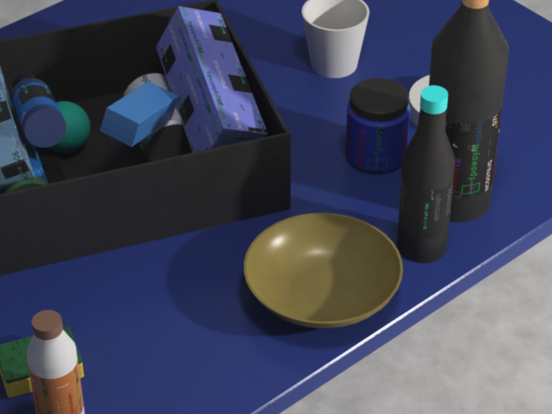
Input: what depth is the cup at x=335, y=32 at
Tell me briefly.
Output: Depth: 2.02 m.
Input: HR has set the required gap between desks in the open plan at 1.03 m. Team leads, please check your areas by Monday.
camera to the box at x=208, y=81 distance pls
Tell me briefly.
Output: Maybe 1.85 m.
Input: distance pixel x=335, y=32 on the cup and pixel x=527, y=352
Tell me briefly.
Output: 0.94 m
